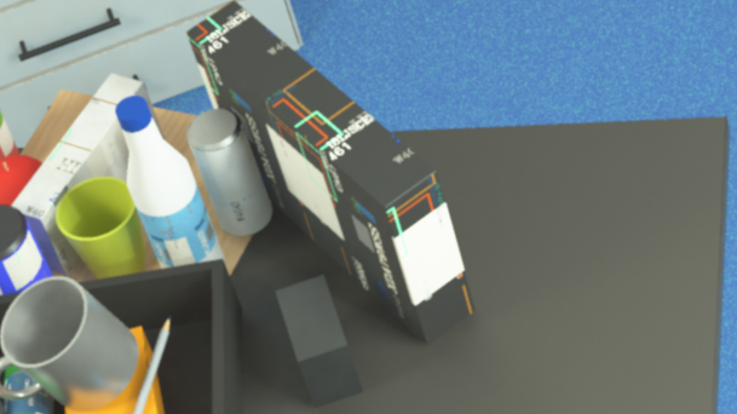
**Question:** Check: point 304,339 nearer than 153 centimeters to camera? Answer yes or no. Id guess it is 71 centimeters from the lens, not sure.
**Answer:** No.

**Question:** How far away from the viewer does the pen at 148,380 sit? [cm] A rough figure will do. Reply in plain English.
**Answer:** It's roughly 227 centimeters from the lens.

